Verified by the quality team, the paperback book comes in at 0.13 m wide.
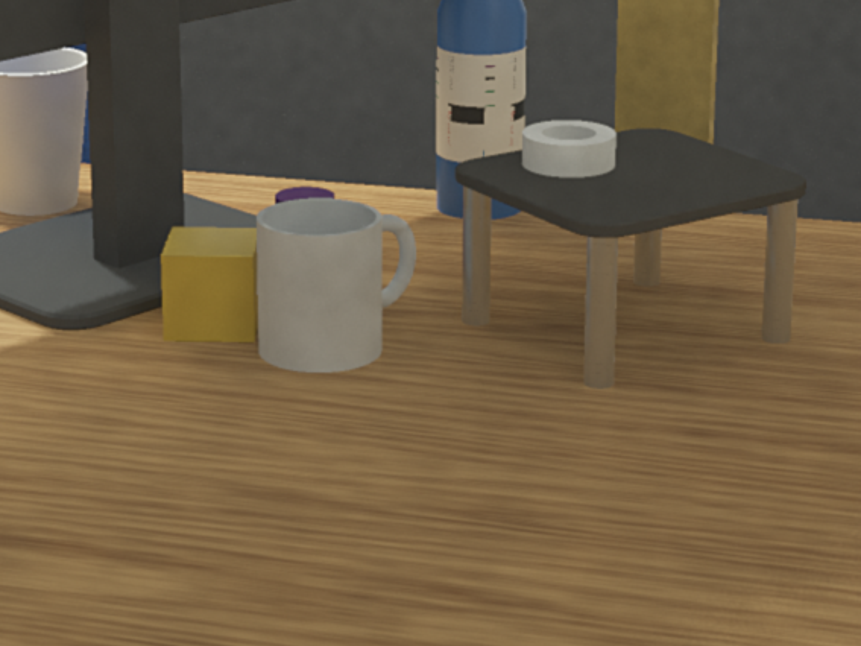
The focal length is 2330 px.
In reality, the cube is 0.05 m wide.
